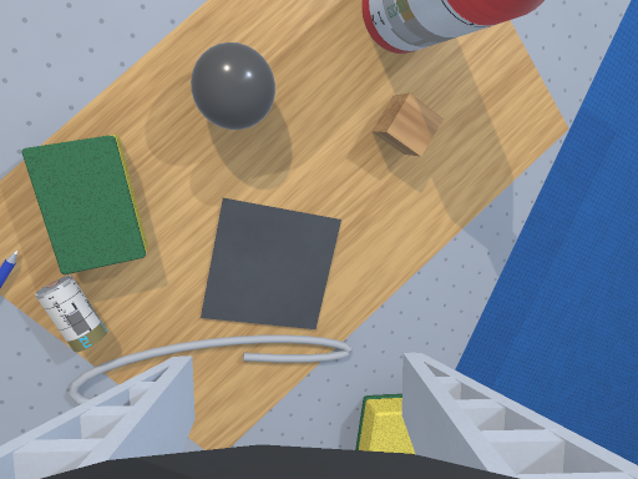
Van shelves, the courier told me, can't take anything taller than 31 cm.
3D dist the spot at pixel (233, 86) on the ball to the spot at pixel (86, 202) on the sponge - 12.5 cm
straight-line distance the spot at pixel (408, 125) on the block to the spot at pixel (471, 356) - 133.6 cm
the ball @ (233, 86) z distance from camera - 28.8 cm
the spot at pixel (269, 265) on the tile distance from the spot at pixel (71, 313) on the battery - 14.7 cm
